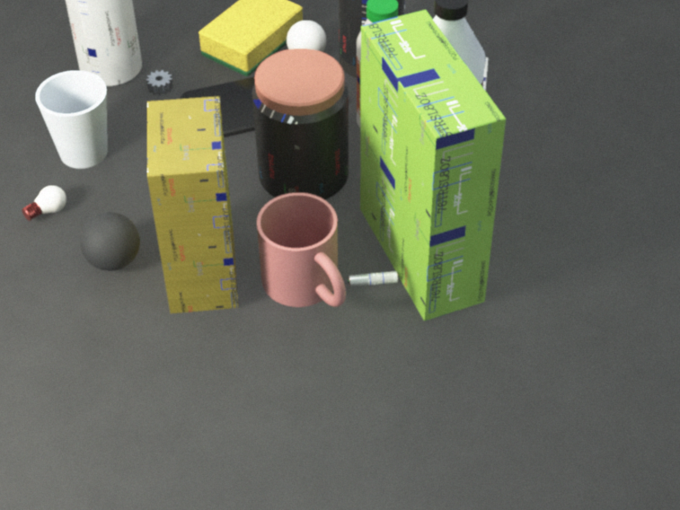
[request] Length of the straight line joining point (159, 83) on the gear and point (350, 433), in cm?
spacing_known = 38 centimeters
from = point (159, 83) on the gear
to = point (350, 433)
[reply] Straight line: 38 centimeters.
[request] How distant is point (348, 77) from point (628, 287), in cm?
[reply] It comes to 31.4 centimeters.
